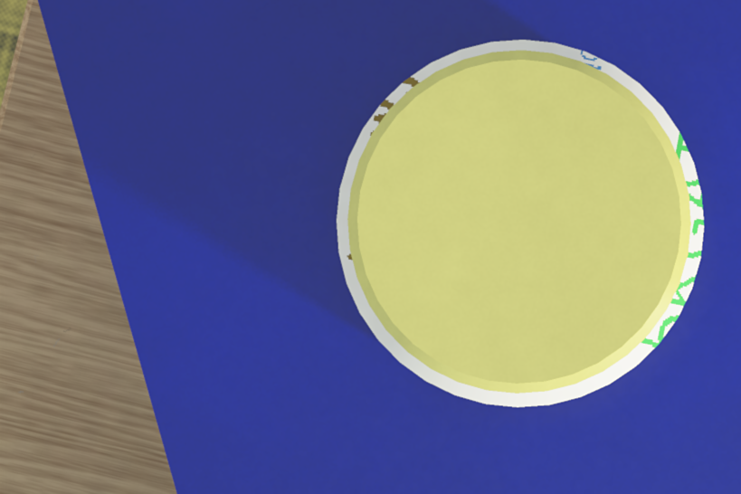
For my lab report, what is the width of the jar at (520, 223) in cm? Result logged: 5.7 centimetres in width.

5.7 centimetres

